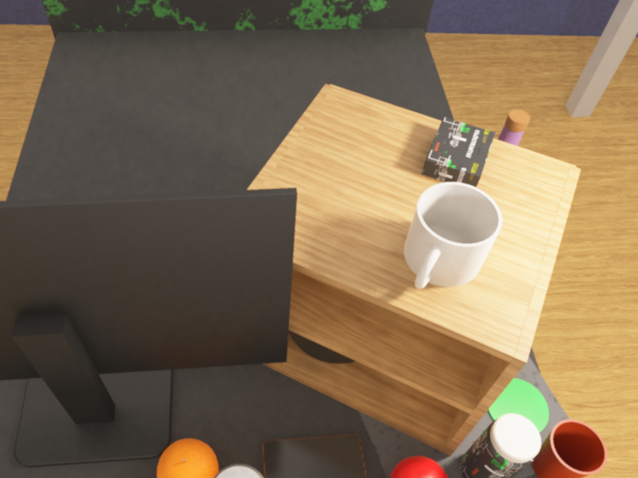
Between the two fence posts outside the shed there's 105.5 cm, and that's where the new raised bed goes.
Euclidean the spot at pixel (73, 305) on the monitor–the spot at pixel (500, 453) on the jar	53.2 cm.
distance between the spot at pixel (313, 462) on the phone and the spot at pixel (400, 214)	37.7 cm.
